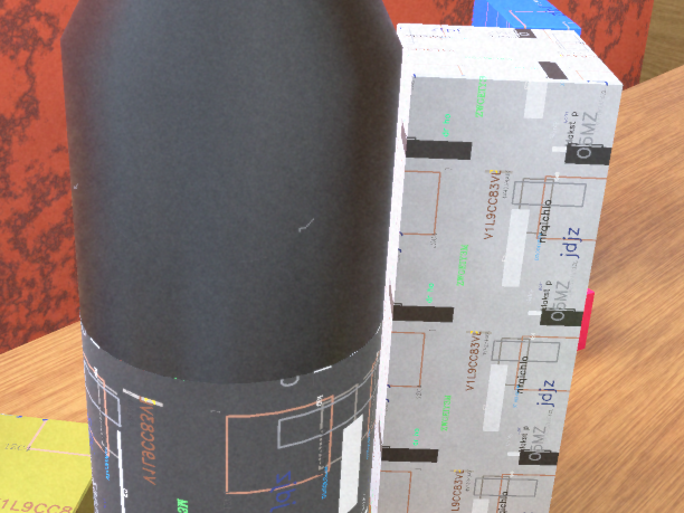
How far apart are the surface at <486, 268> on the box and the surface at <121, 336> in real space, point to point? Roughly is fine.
roughly 15 cm

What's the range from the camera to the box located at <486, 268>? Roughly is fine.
roughly 37 cm

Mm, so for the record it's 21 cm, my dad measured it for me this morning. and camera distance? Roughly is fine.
21 cm

